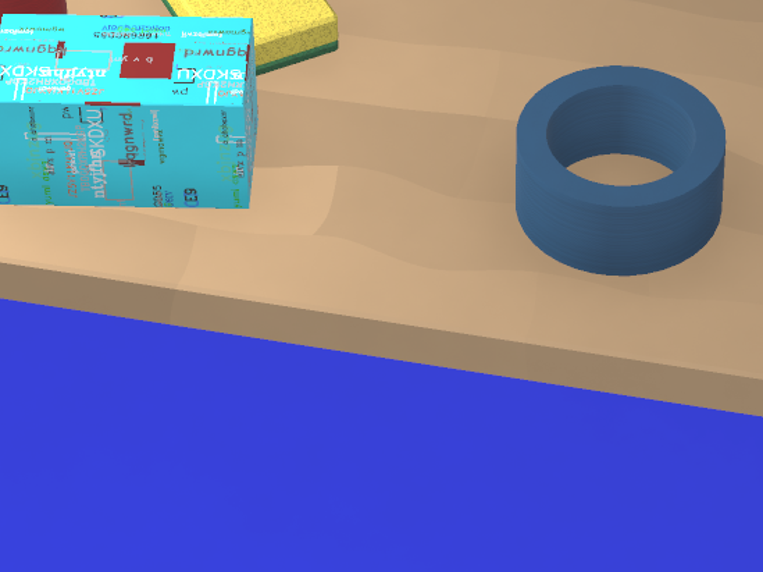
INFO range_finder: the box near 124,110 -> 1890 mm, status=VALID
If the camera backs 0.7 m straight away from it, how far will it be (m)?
2.59
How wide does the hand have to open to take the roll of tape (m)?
0.1
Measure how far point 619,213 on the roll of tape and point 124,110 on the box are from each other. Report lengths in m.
0.25
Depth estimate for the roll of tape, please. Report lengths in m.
1.87
